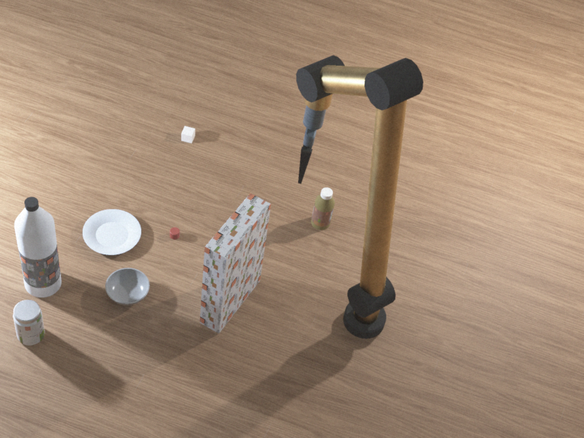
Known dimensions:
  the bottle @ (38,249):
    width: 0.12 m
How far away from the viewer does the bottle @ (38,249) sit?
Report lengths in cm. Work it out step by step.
Actual size: about 12.0 cm (given)
Opposite edges: (19, 250), (57, 243)
Apparent size = sqrt((57 - 19)^2 + (250 - 243)^2) = 39 px
Focal length: about 1020 px
Depth = focal length * actual size / apparent size = 1020 * 12.0 / 39 = 313.8 cm
